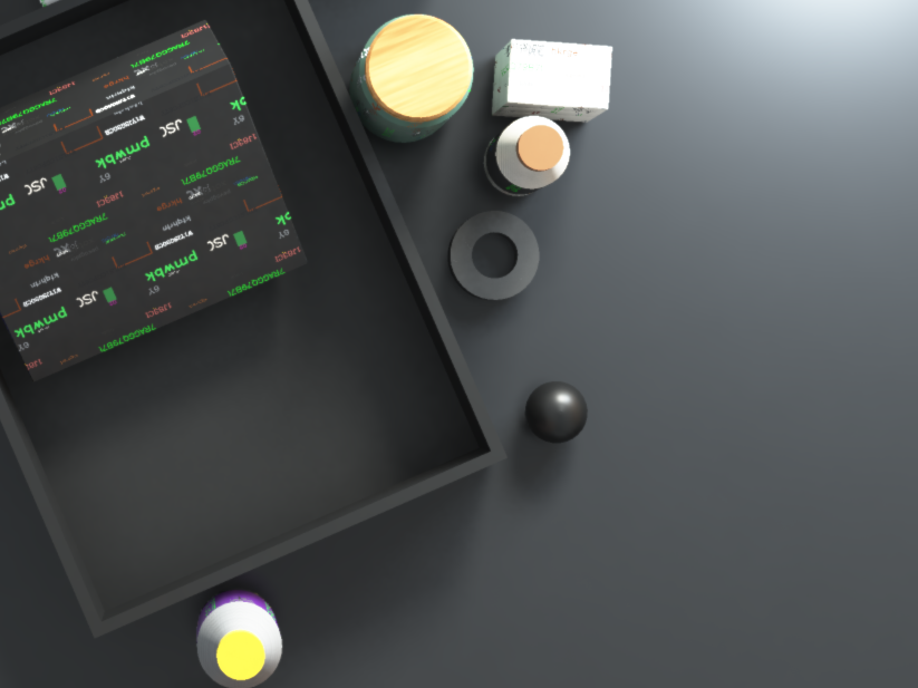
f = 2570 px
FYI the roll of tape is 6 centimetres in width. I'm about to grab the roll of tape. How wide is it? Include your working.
Actual size = 6.0 cm (given)
No estimate is needed, so the answer is 6.0 cm.
